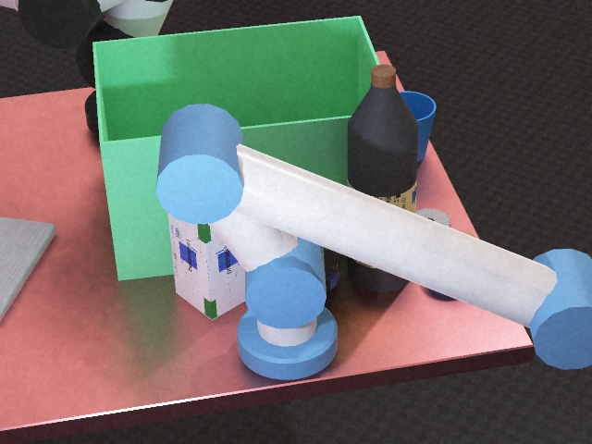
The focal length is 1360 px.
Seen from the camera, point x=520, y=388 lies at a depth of 258 centimeters.
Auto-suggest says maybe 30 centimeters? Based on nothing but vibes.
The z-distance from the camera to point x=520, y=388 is 258 centimeters.
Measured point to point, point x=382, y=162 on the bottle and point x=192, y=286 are 30 centimeters apart.
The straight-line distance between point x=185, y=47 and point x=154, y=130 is 14 centimeters.
